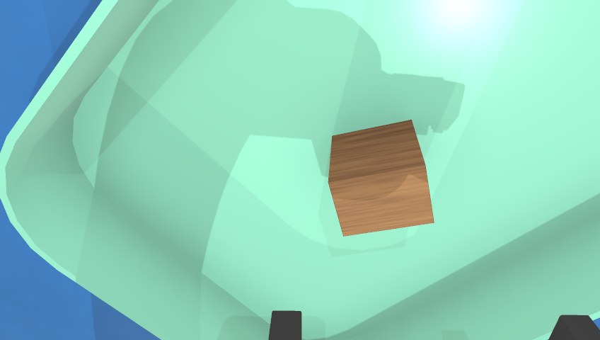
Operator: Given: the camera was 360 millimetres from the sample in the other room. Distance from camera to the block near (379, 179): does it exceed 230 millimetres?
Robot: nope
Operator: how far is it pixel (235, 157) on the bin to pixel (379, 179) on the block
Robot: Going straight from pixel (235, 157) on the bin to pixel (379, 179) on the block covers 91 millimetres.
